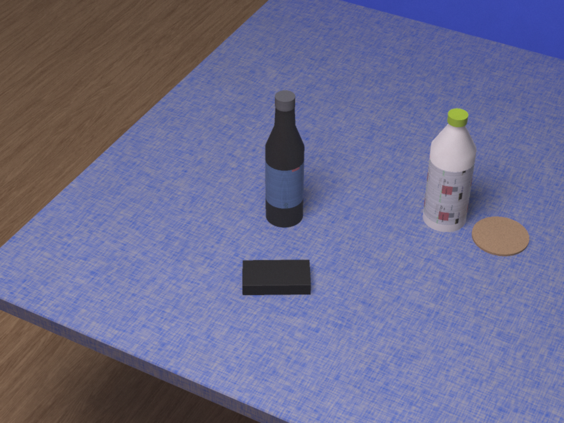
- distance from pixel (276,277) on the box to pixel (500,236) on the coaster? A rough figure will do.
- 0.4 meters
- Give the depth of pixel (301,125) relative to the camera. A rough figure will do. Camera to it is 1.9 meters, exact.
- 1.9 meters
